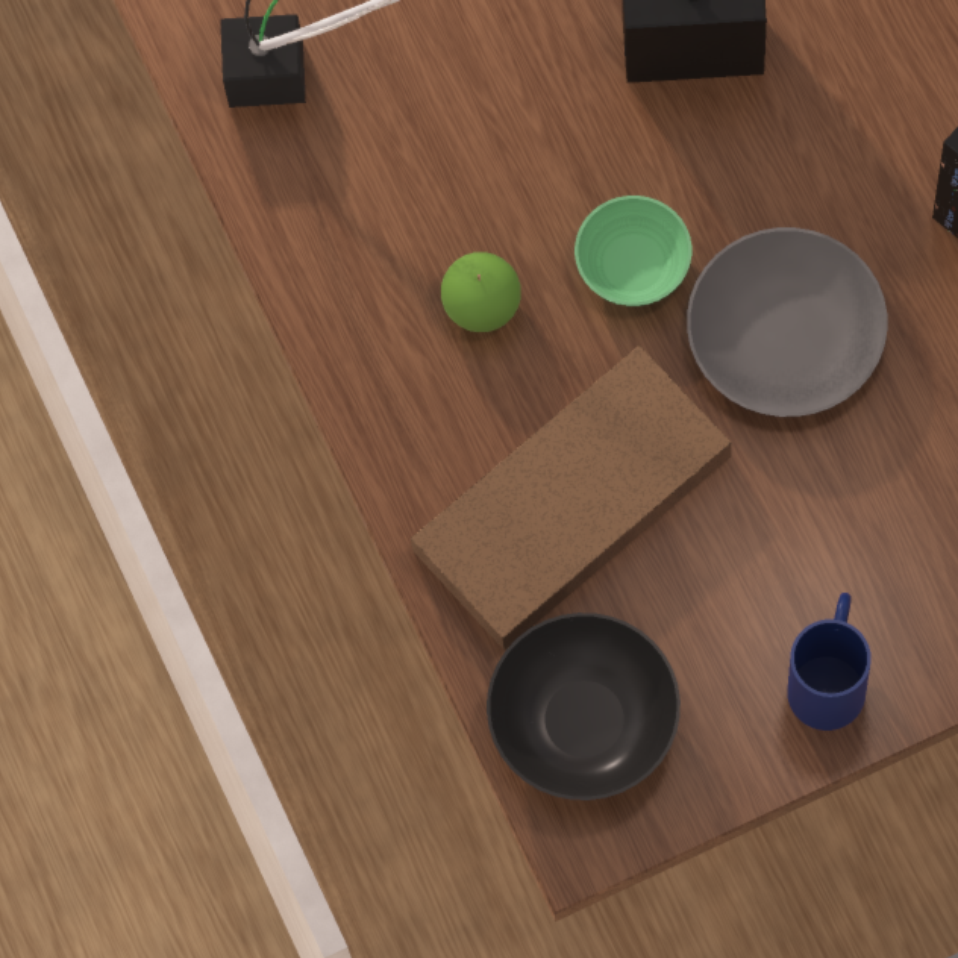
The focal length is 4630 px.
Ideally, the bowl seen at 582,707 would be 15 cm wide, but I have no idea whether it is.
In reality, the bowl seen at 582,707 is 16 cm wide.
